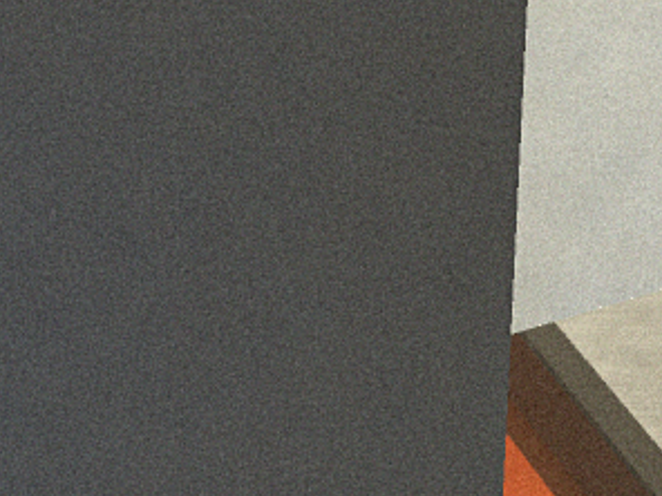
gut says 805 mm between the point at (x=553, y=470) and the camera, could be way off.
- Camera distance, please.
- Its depth is about 654 mm.
